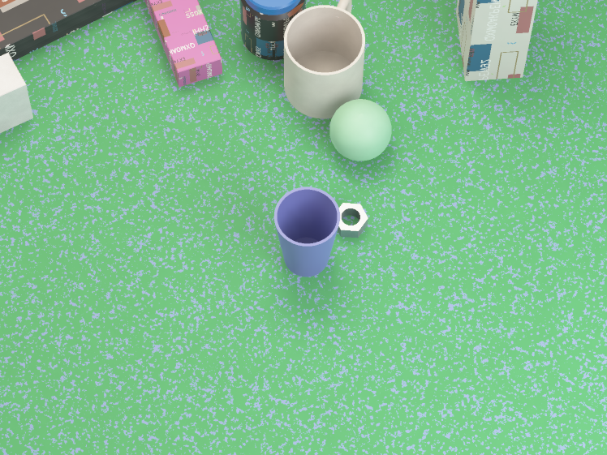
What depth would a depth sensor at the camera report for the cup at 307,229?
2.31 metres

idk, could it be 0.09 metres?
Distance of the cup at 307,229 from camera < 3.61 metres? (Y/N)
Y

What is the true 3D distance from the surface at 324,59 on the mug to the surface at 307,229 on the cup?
0.22 metres

